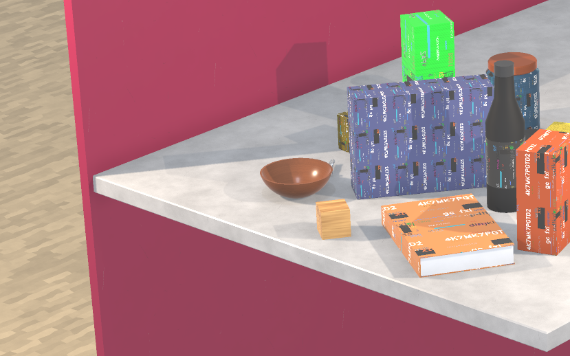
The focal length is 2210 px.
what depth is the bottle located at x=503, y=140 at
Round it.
around 3.3 metres
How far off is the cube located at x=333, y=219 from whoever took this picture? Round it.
around 3.3 metres
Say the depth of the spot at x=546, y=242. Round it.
around 3.2 metres
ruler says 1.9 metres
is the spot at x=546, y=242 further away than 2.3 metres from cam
no
